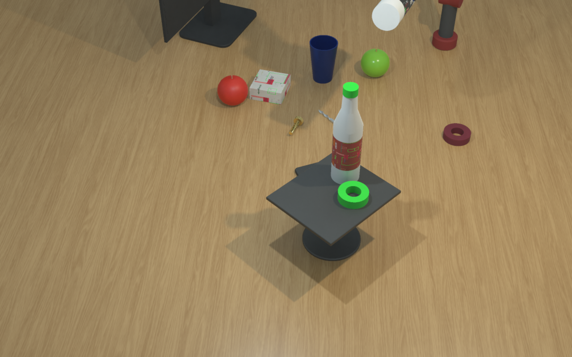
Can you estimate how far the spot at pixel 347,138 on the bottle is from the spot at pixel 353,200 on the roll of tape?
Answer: approx. 0.13m
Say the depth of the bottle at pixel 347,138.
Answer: approx. 1.51m
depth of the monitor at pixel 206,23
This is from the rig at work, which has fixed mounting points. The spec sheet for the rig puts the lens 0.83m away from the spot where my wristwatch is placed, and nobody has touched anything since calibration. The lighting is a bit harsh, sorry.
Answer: approx. 2.3m
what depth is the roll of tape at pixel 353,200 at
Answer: approx. 1.54m
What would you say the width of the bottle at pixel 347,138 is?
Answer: approx. 0.06m
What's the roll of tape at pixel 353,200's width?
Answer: approx. 0.06m
